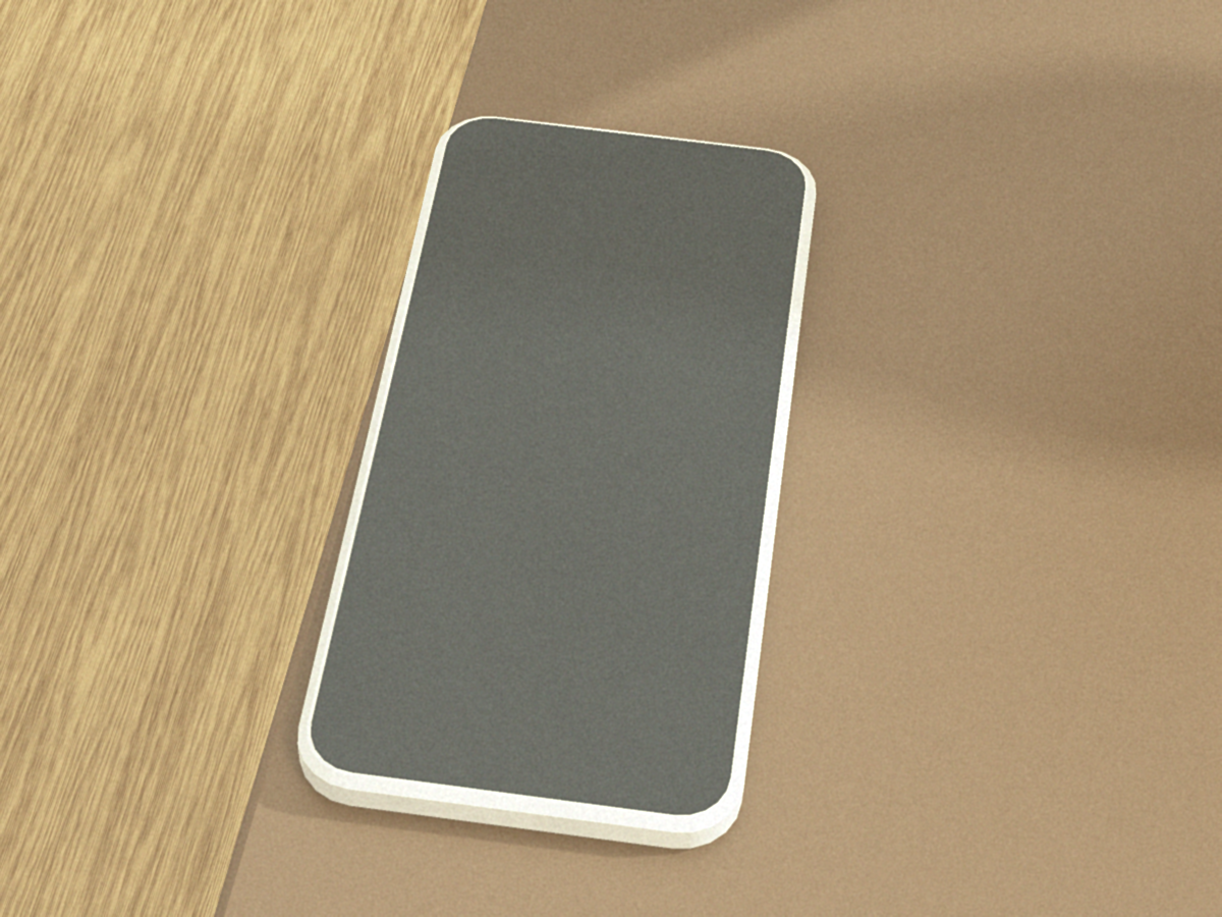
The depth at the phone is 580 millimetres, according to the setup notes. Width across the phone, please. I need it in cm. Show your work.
Depth = 58.0 cm (from the question)
Endpoints: (363, 453), (777, 505)
Apparent size = √((777 - 363)² + (505 - 453)²) = 417 px
Focal length ≈ 2820 px
Actual size = depth × apparent size / focal length = 58.0 × 417 / 2820 = 8.6 cm
